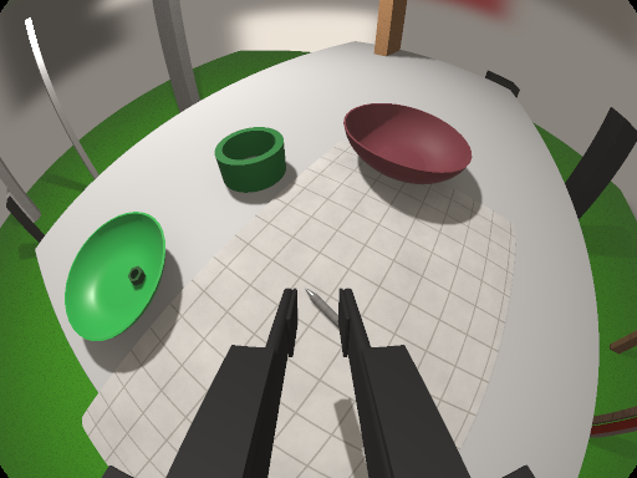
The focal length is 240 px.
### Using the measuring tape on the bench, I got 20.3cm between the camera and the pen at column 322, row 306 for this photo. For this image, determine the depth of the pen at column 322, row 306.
20.3cm

